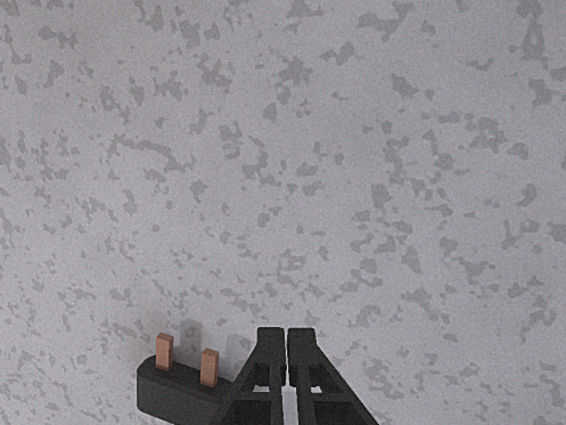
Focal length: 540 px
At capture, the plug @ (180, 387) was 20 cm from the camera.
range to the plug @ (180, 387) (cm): 20
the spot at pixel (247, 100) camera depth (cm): 16
